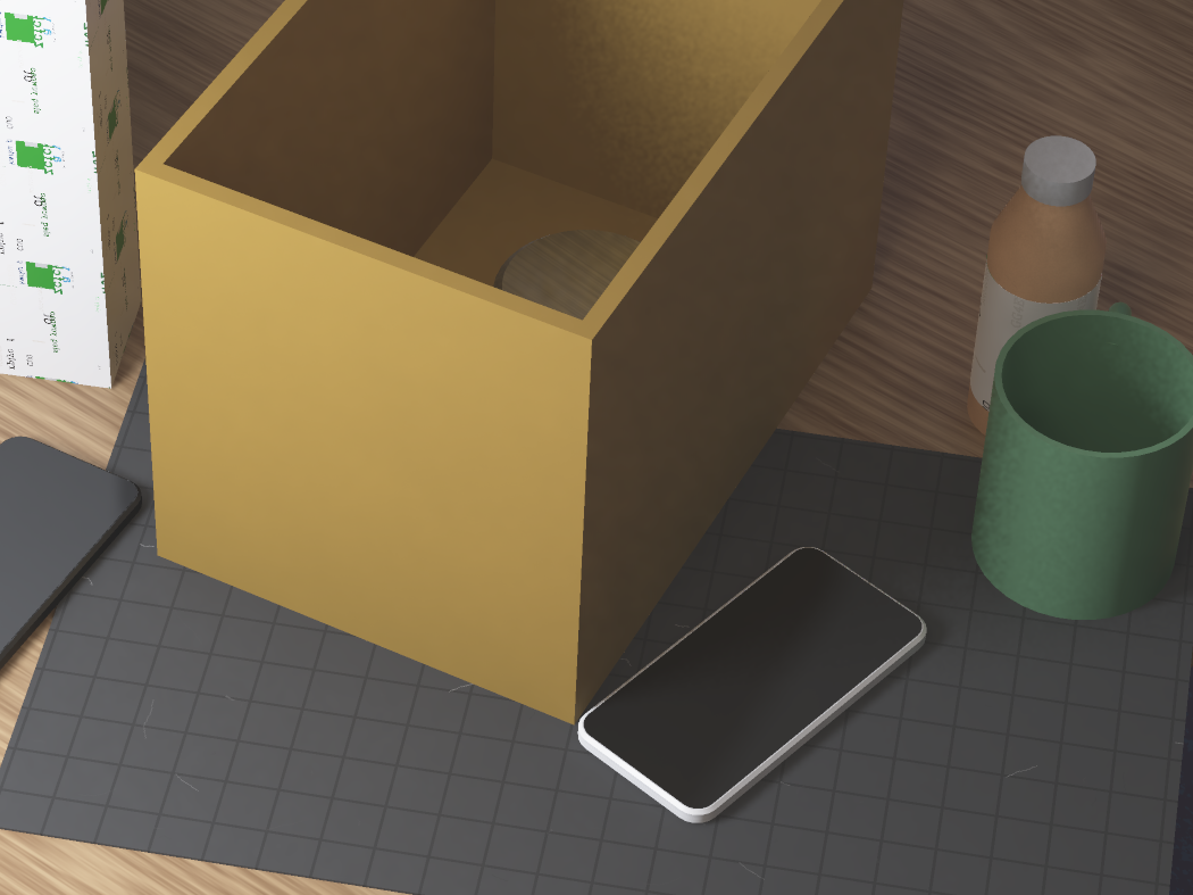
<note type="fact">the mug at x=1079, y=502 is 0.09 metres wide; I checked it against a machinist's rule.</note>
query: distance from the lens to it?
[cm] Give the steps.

Actual size: about 9.0 cm (given)
Opposite edges: (984, 444), (1191, 474)
Size in the image = sqrt((1191 - 984)^2 + (474 - 444)^2) = 209 px
Focal length: about 4200 px
Distance = focal length * actual size / size in the image = 4200 * 9.0 / 209 = 180.9 cm
